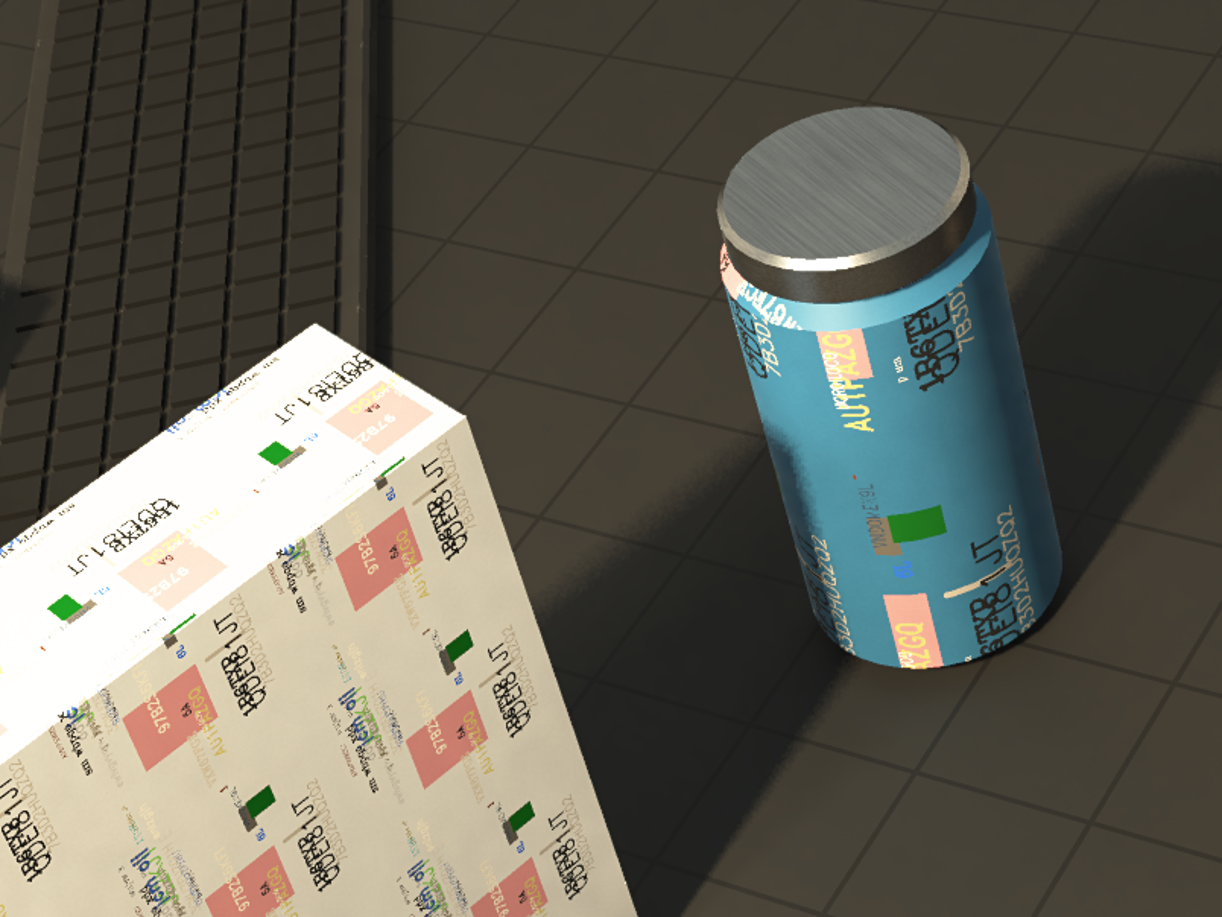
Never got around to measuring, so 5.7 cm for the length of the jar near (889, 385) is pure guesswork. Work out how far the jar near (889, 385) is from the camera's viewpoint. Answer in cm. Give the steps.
Physical size ~ 15.9 cm
Opposite edges: (823, 113), (960, 660)
Size in the image = sqrt((960 - 823)**2 + (660 - 113)**2) = 564 px
Focal length ~ 3530 px
Distance = focal length * physical size / size in the image = 3530 * 15.9 / 564 = 99.5 cm
